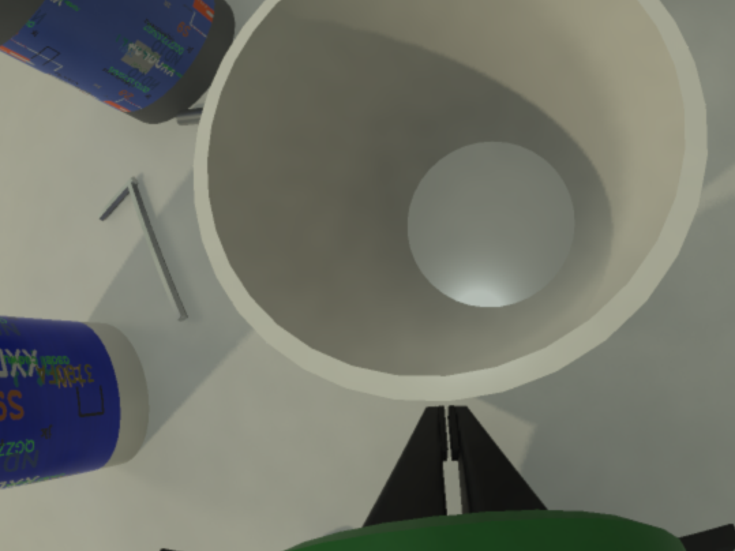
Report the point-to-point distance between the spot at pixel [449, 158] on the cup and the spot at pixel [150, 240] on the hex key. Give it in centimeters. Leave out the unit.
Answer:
11.6
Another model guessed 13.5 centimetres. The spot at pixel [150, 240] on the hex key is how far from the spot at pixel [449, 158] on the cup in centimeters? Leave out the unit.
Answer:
11.6
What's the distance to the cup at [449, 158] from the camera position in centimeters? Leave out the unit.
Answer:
13.3
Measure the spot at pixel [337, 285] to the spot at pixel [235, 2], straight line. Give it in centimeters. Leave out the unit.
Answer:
15.8
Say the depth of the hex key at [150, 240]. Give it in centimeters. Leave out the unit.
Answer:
17.3
